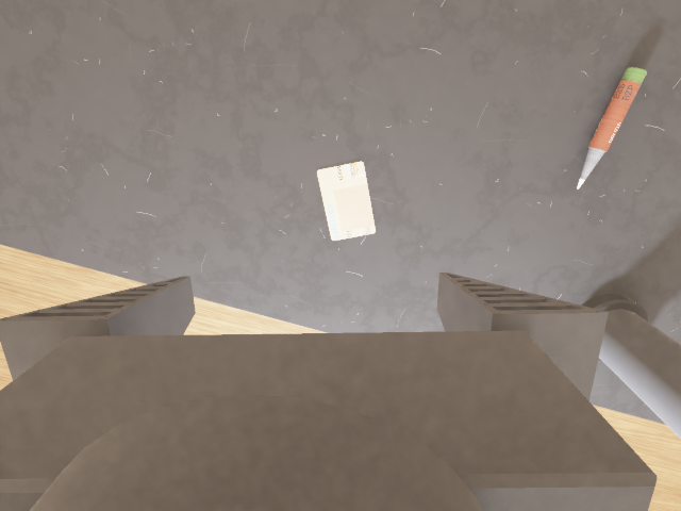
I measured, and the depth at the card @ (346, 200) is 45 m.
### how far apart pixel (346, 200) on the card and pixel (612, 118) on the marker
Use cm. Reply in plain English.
approx 29 centimeters

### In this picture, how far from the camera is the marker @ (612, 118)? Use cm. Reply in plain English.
Estimated at 40 centimeters.

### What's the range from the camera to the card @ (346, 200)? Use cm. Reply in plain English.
I think there's been a mix-up: it looks like 45 centimeters, not 45 m.

